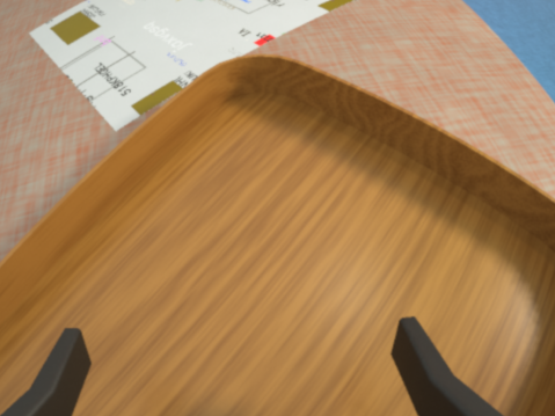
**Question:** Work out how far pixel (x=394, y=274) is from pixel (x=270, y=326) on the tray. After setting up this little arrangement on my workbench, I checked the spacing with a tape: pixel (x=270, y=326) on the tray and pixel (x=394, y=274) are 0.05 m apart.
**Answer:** 0.05 m

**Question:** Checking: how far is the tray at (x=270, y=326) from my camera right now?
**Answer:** 0.136 m

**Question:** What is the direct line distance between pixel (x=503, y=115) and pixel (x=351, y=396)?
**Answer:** 0.167 m

